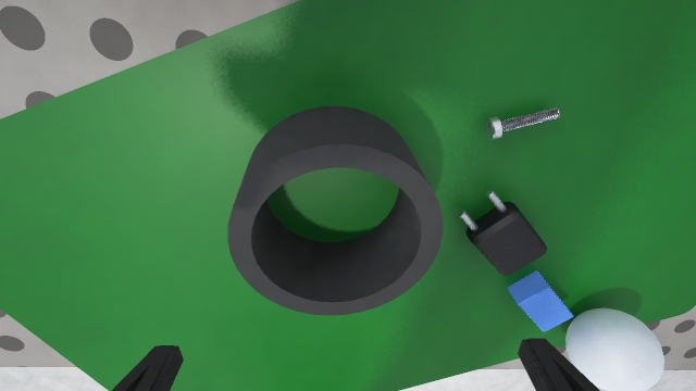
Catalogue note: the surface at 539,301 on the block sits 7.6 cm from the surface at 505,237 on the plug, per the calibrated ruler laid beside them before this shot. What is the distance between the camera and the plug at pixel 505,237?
approximately 22.3 cm
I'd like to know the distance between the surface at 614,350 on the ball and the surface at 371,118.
approximately 24.5 cm
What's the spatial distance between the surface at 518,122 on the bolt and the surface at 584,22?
approximately 5.6 cm
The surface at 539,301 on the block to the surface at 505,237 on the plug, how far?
7.6 cm
